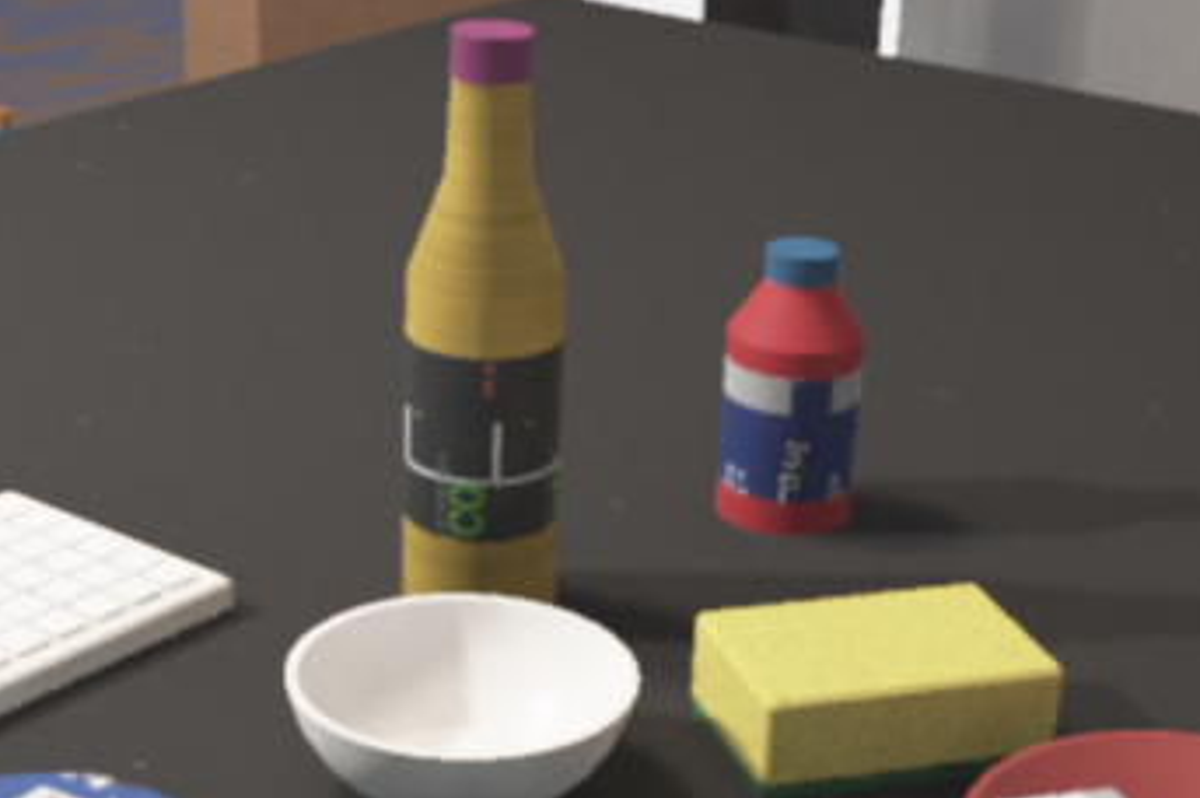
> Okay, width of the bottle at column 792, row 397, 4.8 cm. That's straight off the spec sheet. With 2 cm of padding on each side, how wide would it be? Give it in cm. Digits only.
8.8
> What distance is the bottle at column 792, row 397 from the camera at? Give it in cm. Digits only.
90.5
